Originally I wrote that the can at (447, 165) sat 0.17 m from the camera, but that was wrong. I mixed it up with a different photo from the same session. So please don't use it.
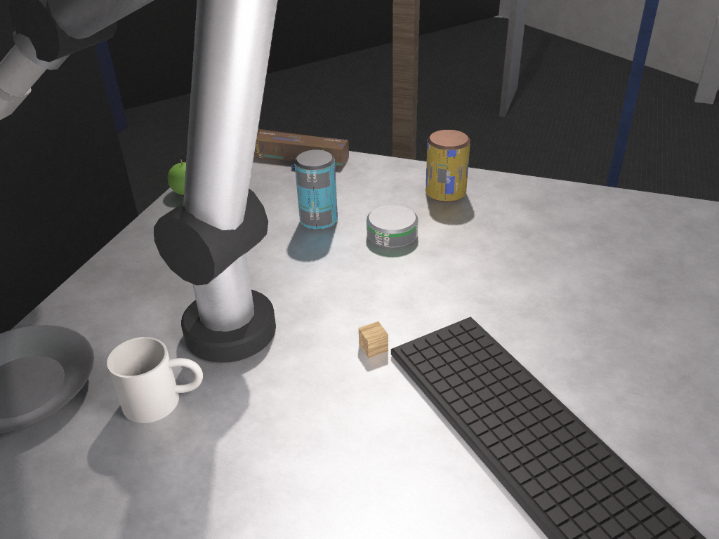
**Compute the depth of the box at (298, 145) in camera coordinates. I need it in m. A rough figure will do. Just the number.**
1.35

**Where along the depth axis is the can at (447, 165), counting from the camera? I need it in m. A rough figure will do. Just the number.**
1.19

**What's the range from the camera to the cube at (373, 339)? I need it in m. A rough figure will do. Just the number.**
0.91

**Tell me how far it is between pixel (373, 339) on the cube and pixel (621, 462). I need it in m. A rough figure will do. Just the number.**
0.33

